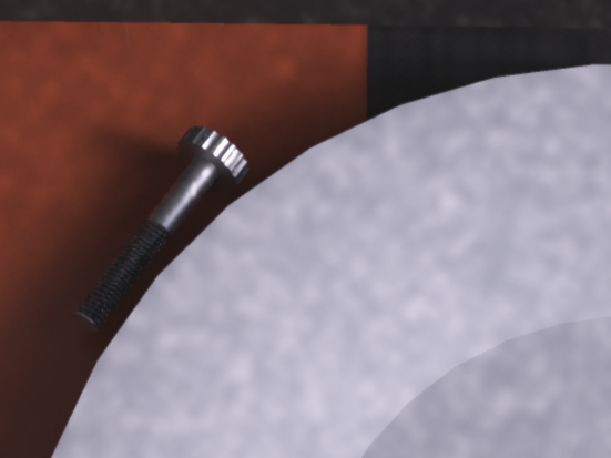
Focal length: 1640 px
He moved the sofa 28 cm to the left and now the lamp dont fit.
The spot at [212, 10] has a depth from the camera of 34 cm.
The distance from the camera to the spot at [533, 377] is 30 cm.
